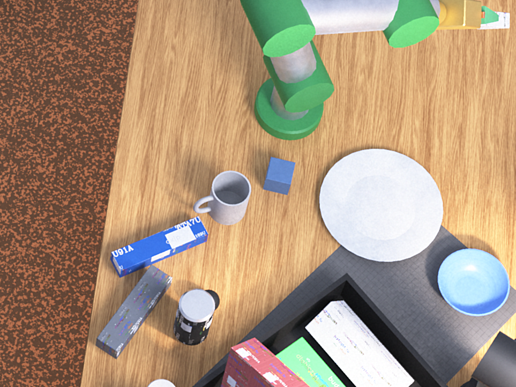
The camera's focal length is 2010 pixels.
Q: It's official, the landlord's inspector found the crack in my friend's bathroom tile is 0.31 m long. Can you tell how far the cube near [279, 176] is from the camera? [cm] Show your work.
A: Real size ≈ 4.9 cm
Edge pixels: (266, 172), (291, 178)
Size in pixels = √((291 - 266)² + (178 - 172)²) = 26 px
Distance from the camera = focal length · real size / size in pixels = 2010 · 4.9 / 26 = 378.8 cm
